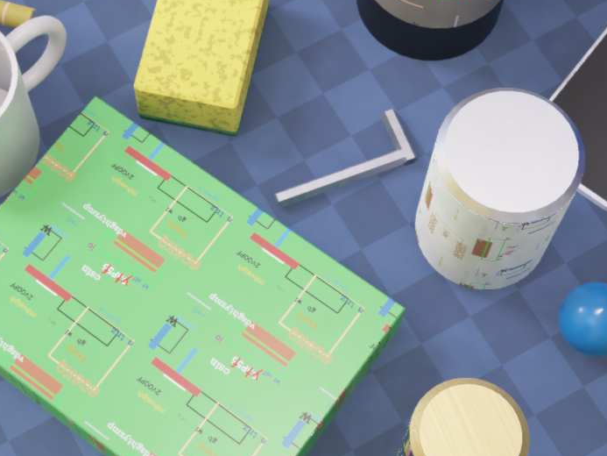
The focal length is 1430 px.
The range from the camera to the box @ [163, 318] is 76 cm.
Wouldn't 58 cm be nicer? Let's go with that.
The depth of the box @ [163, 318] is 76 cm.
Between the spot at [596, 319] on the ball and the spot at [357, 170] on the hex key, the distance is 16 cm.
